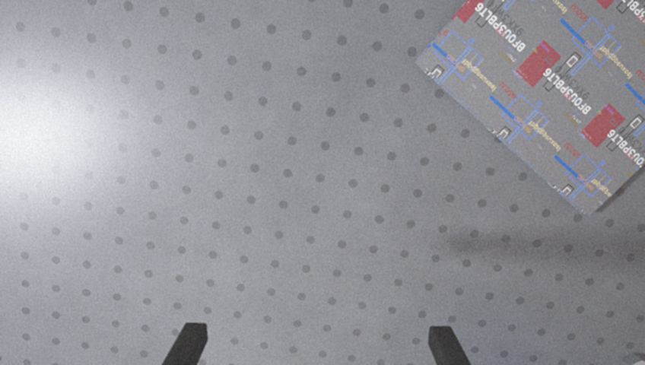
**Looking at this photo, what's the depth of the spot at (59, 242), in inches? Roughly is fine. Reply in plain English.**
10 inches from the camera.

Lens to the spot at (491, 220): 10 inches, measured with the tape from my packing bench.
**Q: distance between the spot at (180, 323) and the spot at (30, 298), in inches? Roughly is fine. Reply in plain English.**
It comes to 4 inches.

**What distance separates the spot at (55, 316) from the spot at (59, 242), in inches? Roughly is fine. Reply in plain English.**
It comes to 2 inches.

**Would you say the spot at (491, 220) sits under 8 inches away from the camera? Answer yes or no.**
no

